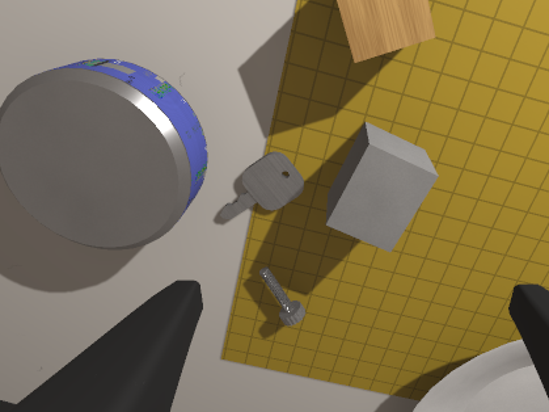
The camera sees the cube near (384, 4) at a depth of 0.153 m.
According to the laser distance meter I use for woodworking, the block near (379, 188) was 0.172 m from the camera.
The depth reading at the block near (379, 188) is 0.172 m.
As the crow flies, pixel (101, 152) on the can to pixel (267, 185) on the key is 0.071 m.
